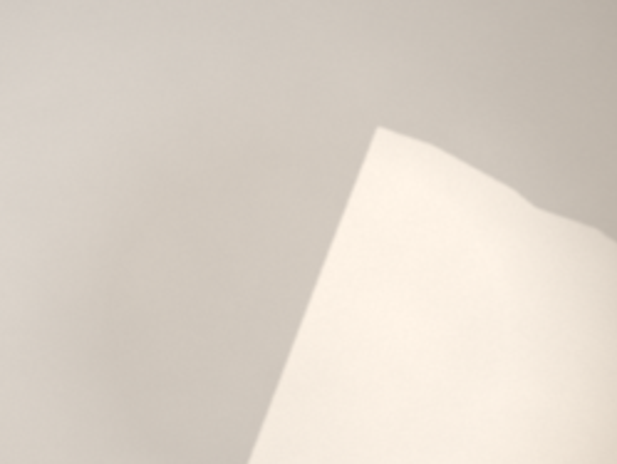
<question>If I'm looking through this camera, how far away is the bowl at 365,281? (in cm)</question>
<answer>17.8 cm</answer>
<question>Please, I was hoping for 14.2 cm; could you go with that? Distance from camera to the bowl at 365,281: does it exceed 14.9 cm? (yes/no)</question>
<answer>Yes</answer>
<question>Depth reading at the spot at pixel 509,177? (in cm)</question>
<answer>17.1 cm</answer>
